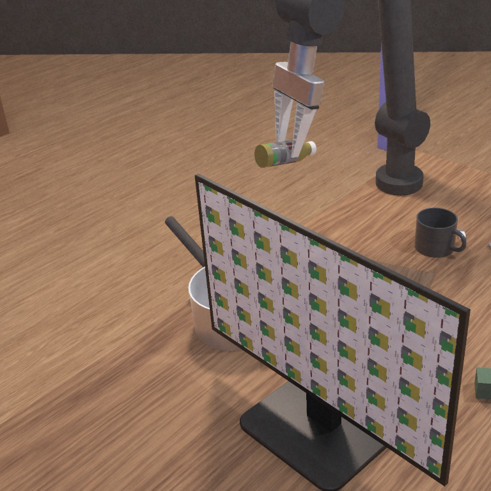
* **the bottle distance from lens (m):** 1.59
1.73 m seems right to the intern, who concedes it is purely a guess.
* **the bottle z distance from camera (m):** 1.59
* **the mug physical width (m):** 0.1
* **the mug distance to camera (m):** 1.63
